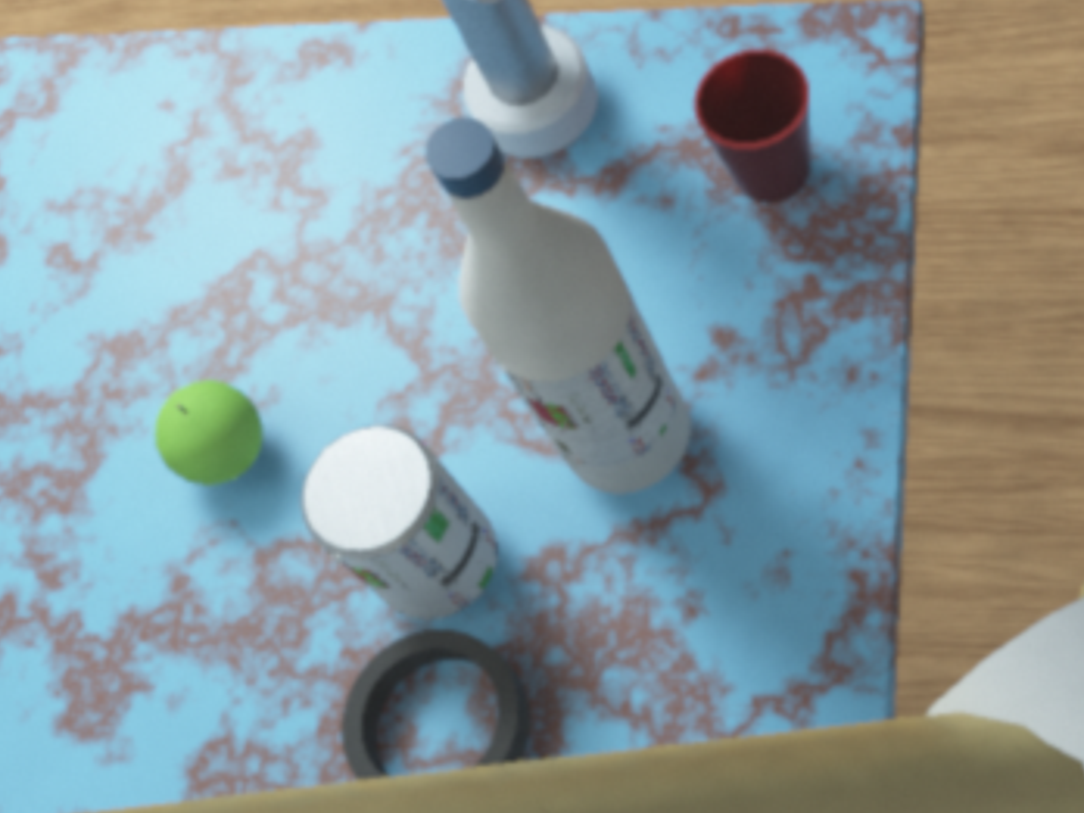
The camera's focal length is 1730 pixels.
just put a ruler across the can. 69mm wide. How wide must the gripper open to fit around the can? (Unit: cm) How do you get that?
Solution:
Physical size: about 6.9 cm (given)
So the width is 6.9 cm.
